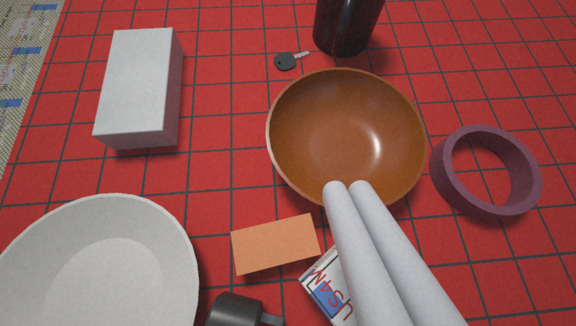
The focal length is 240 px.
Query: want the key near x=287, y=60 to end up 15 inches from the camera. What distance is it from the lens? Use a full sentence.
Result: In camera coordinates, the key near x=287, y=60 has a depth of 11.6 inches.
